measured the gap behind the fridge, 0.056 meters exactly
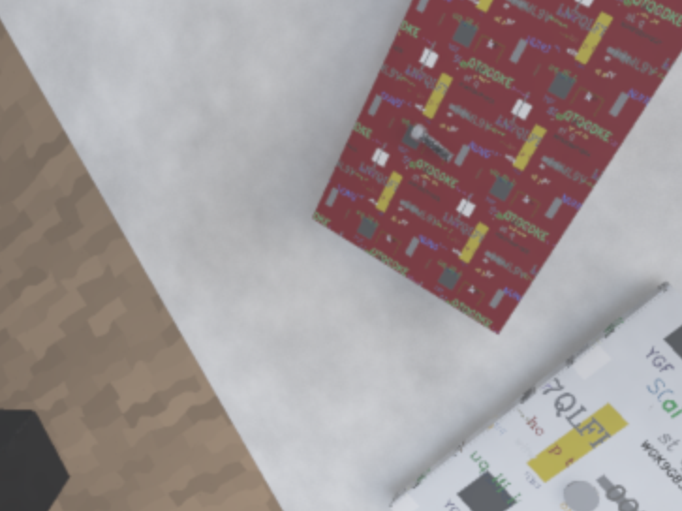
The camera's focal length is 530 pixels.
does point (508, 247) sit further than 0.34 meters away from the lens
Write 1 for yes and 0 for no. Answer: 0
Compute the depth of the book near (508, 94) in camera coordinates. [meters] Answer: 0.25 meters
